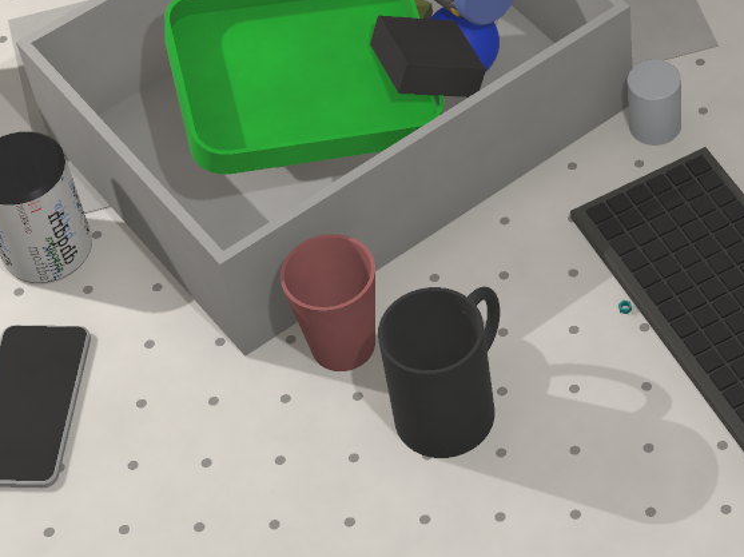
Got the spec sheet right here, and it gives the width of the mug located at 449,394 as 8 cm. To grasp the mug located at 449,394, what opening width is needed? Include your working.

True size = 8.0 cm (as stated)
Answer: 8.0 cm
